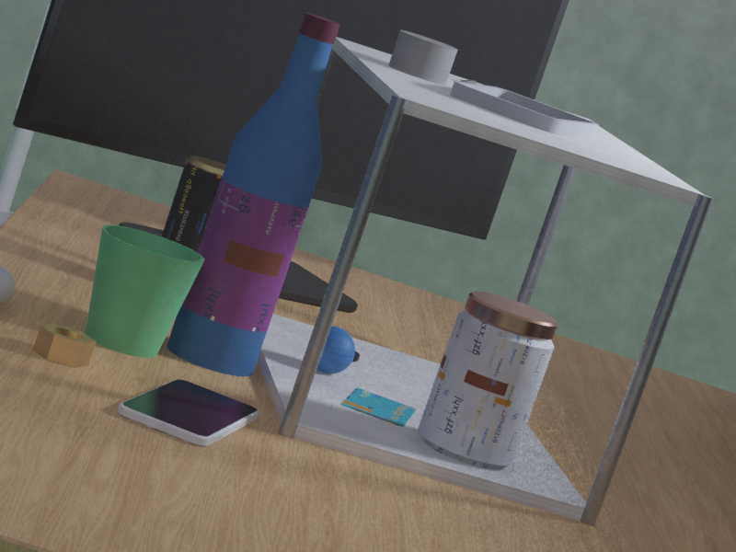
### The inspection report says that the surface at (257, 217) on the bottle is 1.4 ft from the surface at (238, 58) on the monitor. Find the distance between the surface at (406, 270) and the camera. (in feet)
15.5 ft

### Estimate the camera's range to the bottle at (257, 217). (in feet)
6.1 ft

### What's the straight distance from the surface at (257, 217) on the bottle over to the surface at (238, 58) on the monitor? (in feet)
1.4 ft

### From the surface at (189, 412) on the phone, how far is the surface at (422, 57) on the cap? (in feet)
1.3 ft

